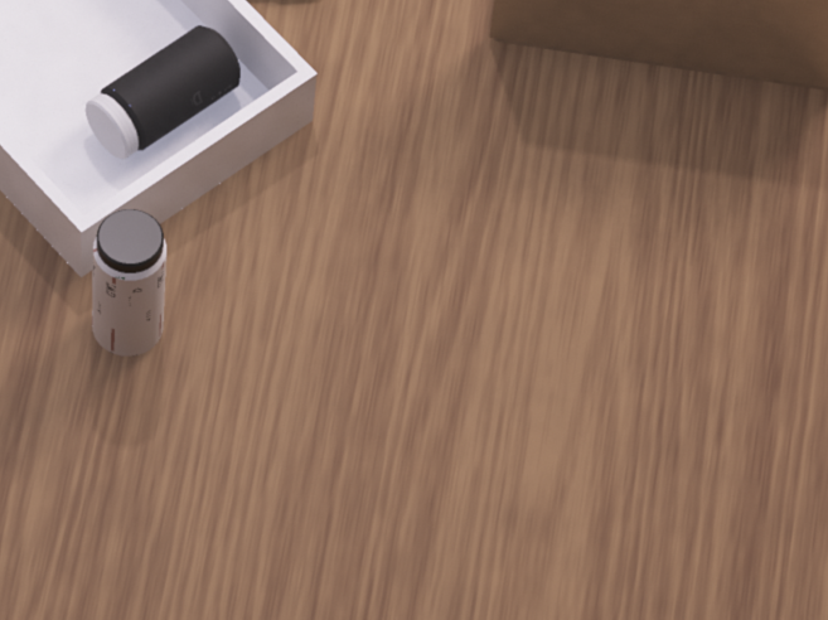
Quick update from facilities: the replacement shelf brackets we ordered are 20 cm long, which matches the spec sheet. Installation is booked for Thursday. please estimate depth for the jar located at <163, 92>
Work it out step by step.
Real size ~ 14.2 cm
Edge pixels: (96, 136), (231, 46)
Size in the image = sqrt((231 - 96)**2 + (136 - 46)**2) = 162 px
Focal length ~ 4490 px
Distance from the camera = focal length * real size / size in the image = 4490 * 14.2 / 162 = 393.6 cm
